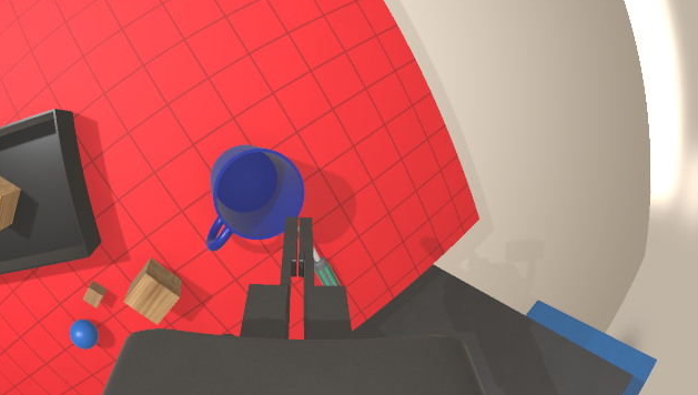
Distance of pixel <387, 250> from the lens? 47 cm
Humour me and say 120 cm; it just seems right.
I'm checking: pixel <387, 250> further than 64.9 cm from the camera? no
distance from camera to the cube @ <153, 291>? 29.2 cm
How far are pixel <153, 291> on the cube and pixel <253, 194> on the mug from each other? 16.1 cm
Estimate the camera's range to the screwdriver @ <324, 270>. 40.8 cm
